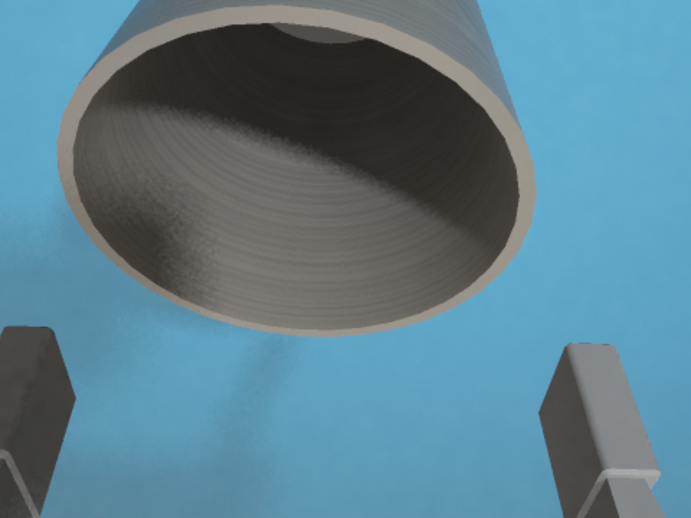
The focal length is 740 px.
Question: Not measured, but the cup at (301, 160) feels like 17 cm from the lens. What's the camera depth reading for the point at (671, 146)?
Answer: 26 cm.

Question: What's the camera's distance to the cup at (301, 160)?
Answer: 20 cm.

